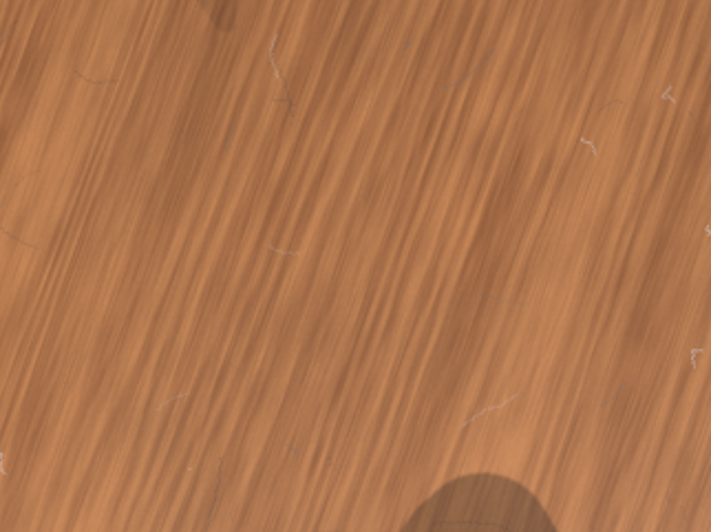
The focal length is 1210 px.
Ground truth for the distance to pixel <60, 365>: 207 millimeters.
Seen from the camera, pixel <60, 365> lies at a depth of 207 millimeters.
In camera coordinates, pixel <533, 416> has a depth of 206 millimeters.
